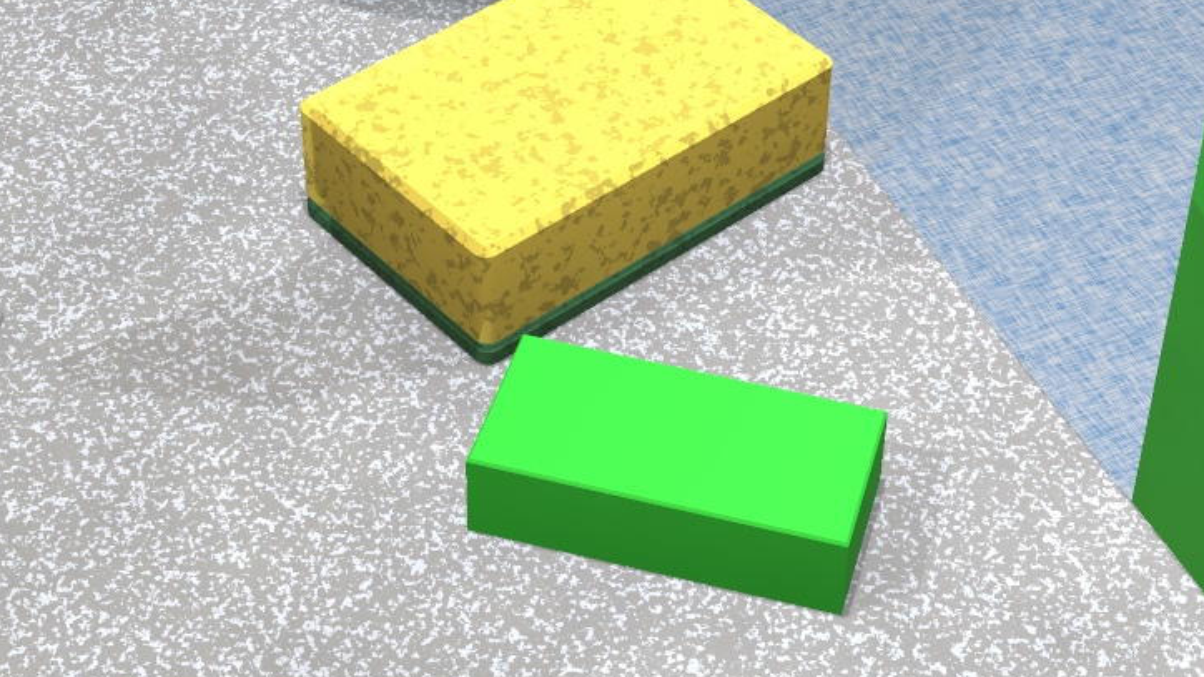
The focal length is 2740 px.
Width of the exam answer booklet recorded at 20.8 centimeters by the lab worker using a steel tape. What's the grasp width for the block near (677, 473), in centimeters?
4.6 centimeters

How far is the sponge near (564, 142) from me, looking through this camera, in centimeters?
66 centimeters

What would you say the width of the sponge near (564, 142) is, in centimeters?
8.1 centimeters

